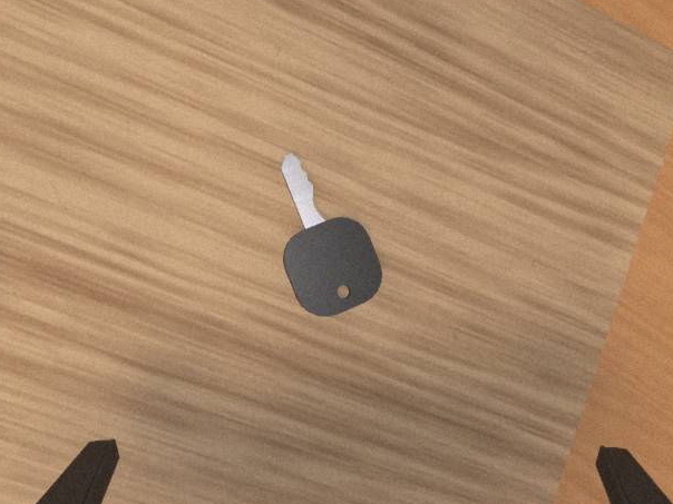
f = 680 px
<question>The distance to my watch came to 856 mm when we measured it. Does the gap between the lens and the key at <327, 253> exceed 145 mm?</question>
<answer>Yes</answer>
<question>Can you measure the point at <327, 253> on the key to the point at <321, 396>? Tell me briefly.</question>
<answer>Somewhere around 42 mm.</answer>
